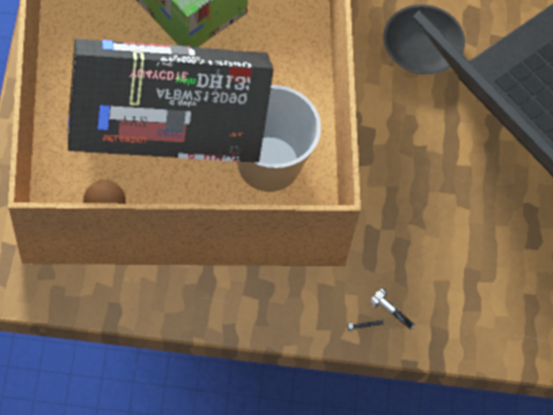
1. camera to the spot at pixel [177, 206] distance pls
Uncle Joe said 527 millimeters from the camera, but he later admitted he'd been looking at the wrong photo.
About 1215 millimeters
